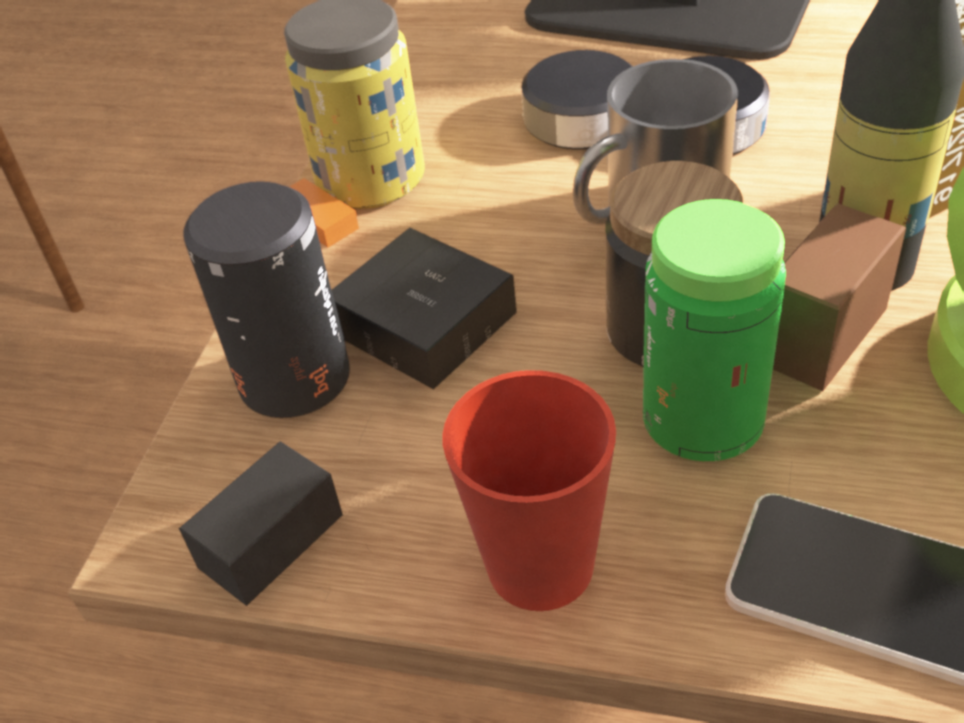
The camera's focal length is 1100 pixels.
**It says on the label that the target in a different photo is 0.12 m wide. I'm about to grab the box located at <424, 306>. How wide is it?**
0.086 m

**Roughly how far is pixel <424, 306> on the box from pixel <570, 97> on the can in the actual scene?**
0.225 m

